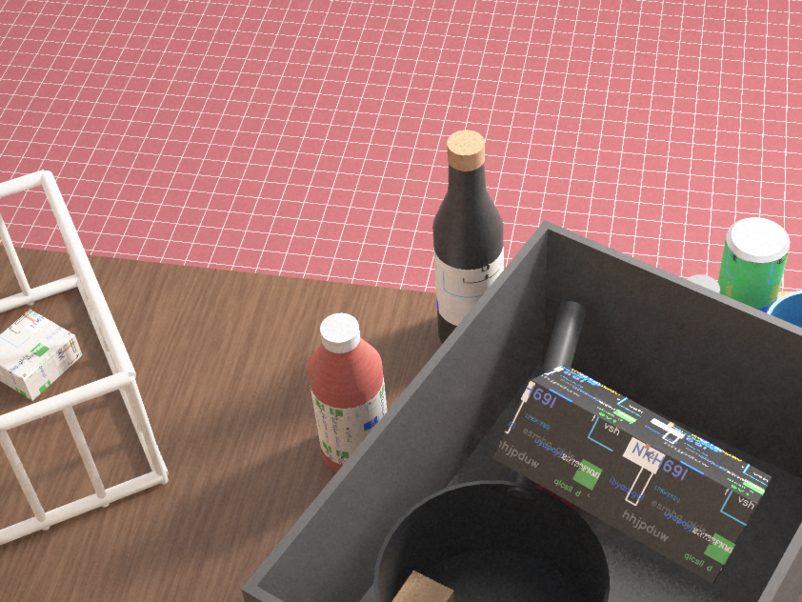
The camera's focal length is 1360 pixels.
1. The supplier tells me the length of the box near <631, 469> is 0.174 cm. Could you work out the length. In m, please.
Roughly 0.174 meters. The 0.174 cm figure must have the wrong number or unit.
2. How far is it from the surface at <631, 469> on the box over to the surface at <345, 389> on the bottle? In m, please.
approx 0.255 meters
